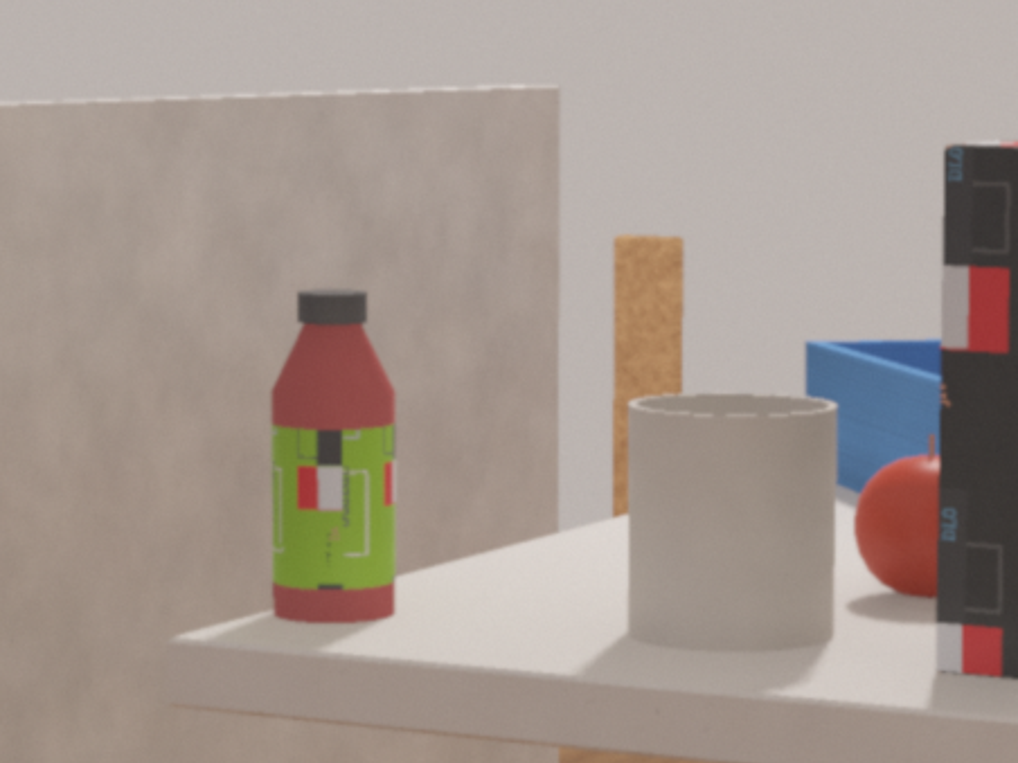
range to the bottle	1.57 meters
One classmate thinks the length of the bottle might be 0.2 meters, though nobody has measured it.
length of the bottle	0.14 meters
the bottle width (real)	0.05 meters
